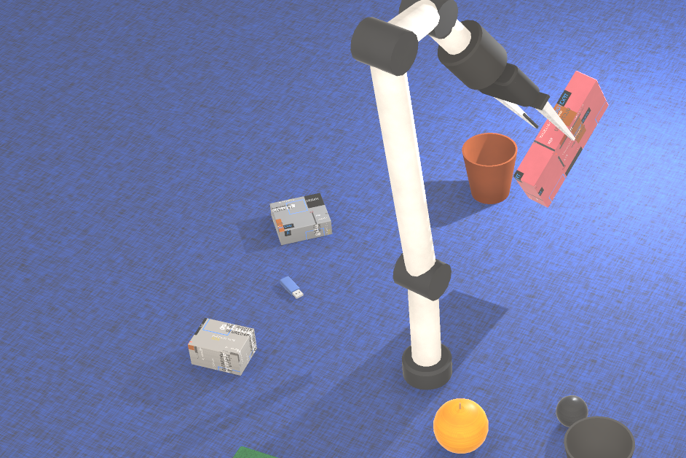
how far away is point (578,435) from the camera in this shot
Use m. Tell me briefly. About 1.92 m.
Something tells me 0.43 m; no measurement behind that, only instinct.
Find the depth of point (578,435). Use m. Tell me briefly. About 1.92 m from the camera.
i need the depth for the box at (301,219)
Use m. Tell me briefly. Estimated at 2.35 m.
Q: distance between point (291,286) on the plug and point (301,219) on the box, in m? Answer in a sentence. That's roughly 0.14 m.
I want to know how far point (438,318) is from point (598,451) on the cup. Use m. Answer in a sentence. I'd say 0.28 m.
